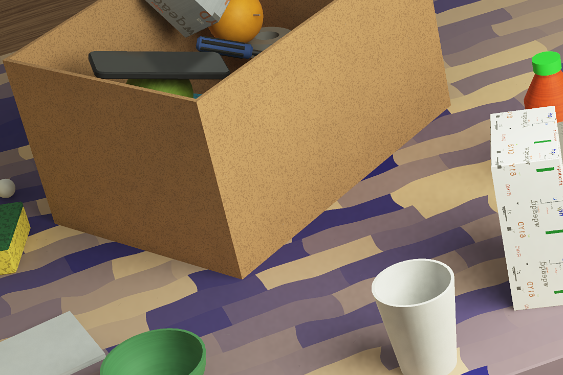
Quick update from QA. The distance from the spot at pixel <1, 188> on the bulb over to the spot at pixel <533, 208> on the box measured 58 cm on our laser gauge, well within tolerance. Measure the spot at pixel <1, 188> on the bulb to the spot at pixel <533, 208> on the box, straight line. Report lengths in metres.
0.58 metres
